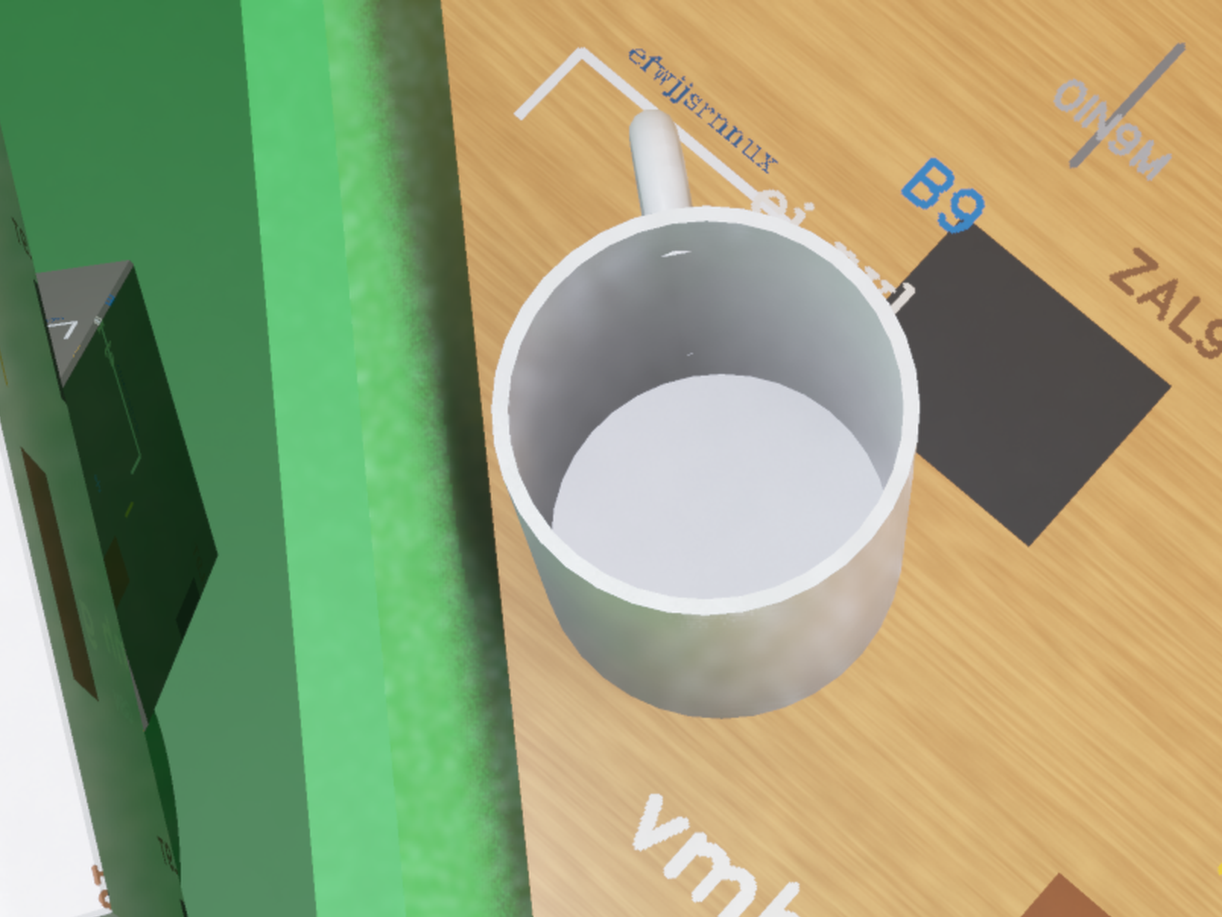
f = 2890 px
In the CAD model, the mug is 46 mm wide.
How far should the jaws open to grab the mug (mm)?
46 mm.
